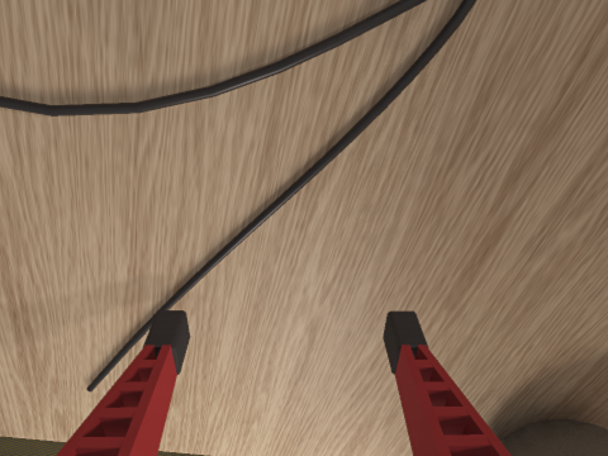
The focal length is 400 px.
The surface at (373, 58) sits 148 mm from the camera.
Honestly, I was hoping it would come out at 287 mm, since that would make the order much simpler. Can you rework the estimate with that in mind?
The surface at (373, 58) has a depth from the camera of 148 mm.
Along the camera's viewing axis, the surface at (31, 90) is 150 mm out.
